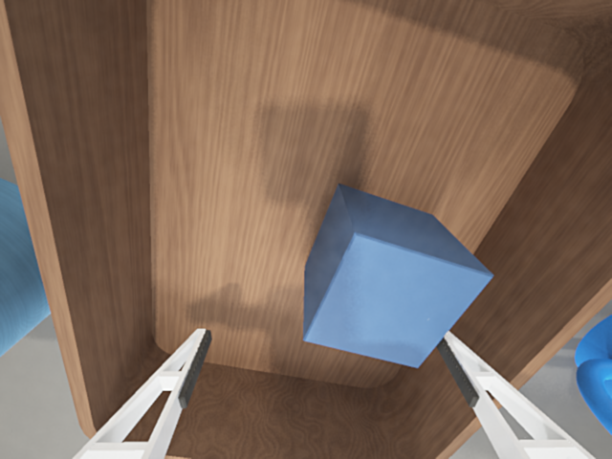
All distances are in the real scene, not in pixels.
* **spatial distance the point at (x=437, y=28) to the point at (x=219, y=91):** 3.1 inches
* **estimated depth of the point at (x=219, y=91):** 3.9 inches
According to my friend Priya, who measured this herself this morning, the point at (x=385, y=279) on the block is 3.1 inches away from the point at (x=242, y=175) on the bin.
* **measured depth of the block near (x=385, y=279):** 3.5 inches
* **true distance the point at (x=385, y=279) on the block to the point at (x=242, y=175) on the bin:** 3.1 inches
